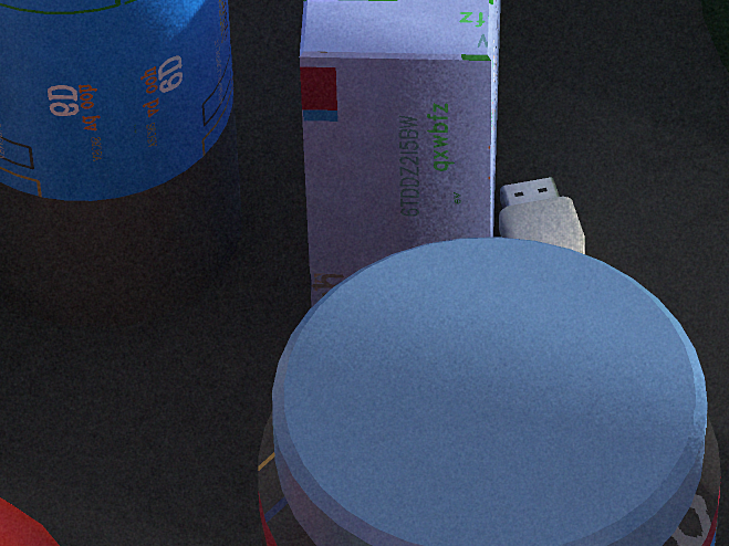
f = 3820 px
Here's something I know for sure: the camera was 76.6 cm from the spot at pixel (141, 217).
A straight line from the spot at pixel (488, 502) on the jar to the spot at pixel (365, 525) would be 1.9 cm long.
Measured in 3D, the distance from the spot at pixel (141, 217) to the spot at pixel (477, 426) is 17.8 cm.
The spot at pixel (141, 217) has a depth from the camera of 76.6 cm.
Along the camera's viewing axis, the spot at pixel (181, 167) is 76.3 cm out.
